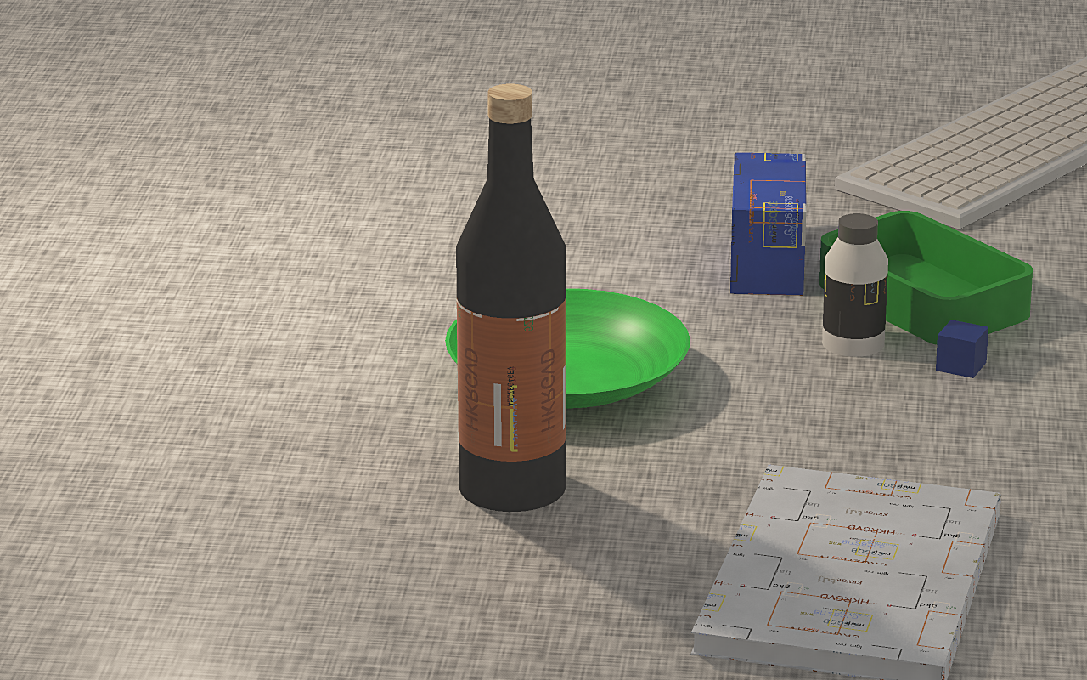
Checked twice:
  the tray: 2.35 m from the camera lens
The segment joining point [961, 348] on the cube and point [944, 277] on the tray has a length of 0.15 m.
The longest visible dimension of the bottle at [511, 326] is 0.26 m.
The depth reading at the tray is 2.35 m.
